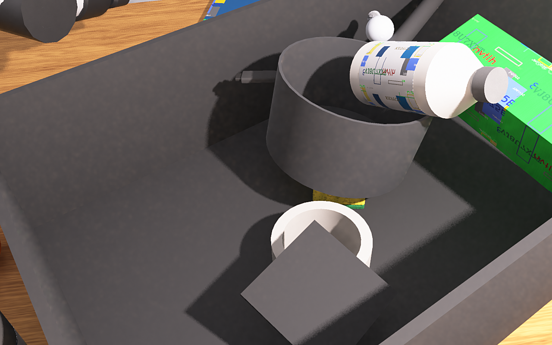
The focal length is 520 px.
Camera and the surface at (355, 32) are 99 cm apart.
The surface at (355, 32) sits 99 cm from the camera.
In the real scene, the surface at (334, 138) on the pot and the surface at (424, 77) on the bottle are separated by 13.5 cm, point to point.
